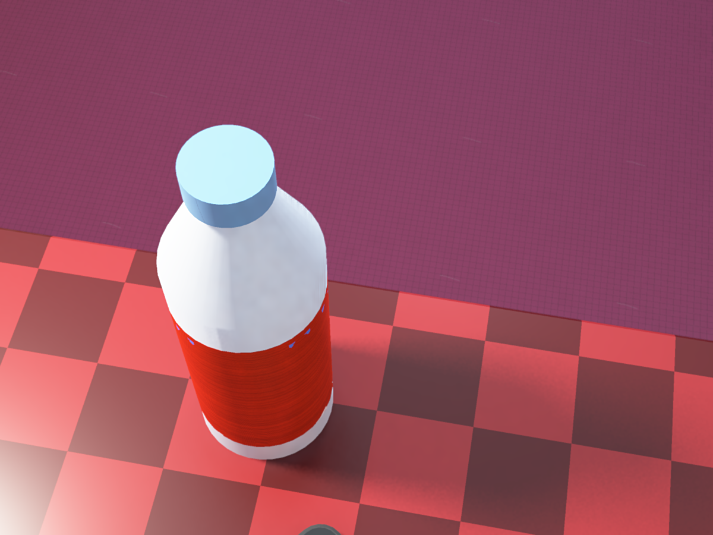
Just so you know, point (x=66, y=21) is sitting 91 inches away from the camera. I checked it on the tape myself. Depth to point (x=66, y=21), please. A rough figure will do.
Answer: 91 inches
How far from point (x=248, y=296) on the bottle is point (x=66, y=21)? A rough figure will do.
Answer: 80 inches
